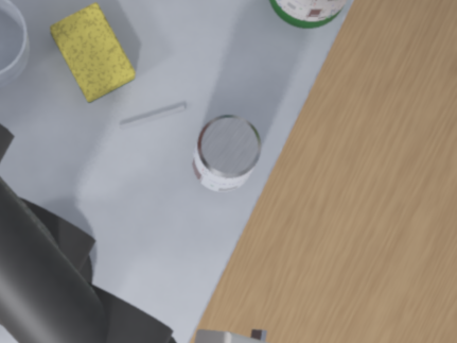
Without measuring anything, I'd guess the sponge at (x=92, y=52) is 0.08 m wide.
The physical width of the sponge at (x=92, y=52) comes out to 0.06 m.
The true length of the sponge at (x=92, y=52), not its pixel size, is 0.09 m.
